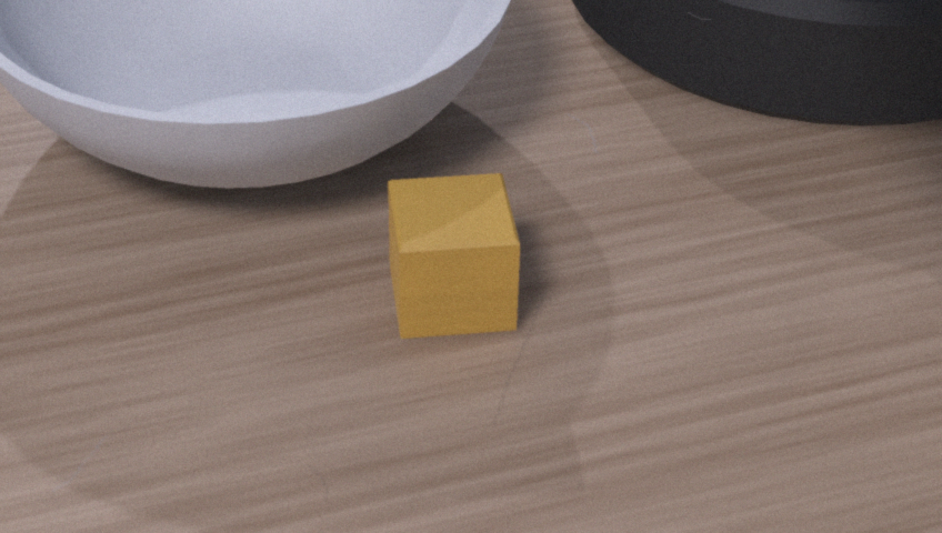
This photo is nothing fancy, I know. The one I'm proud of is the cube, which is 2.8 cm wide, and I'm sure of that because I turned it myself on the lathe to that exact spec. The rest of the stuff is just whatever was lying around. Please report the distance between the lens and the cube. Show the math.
True size ≈ 2.8 cm (your figure)
Edge pixels: (390, 259), (519, 251)
Size in the image = √((519 − 390)² + (259 − 251)²) = 129 px
Focal length ≈ 1670 px
Depth = focal length × true size / size in the image = 1670 × 2.8 / 129 = 36.2 cm
